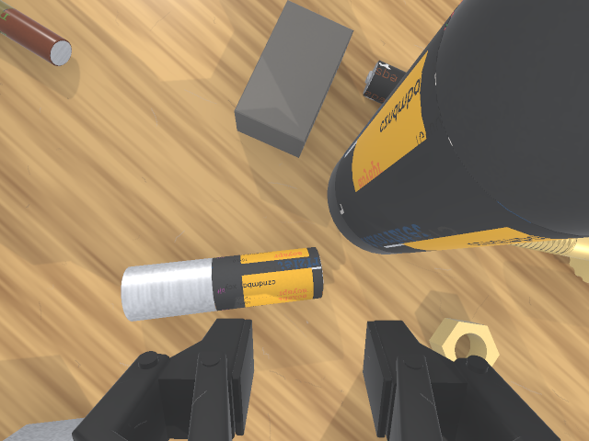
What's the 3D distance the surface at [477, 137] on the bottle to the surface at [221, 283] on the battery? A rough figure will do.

0.09 meters

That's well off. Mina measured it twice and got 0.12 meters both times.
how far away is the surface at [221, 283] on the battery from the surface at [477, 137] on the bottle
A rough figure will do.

0.12 meters

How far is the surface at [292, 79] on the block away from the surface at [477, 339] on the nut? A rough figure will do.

0.16 meters

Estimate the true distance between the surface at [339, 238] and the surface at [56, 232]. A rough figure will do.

0.14 meters

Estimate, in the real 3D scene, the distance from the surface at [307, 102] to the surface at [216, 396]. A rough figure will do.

0.13 meters

